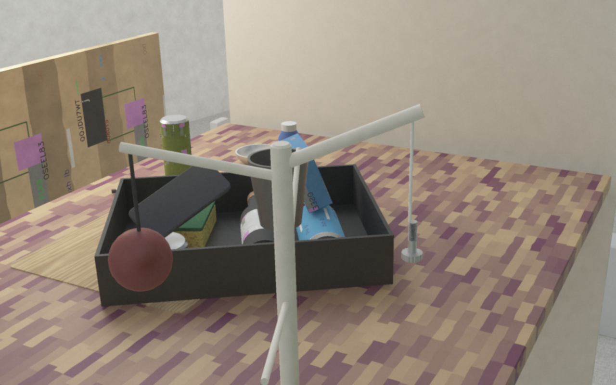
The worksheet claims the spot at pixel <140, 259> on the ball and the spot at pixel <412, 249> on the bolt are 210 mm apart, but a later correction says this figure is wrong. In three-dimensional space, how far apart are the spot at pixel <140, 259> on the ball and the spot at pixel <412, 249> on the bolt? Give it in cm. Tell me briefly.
Around 24.3 cm.
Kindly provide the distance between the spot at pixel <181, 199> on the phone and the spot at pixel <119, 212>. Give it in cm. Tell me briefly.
They're about 12.2 cm apart.
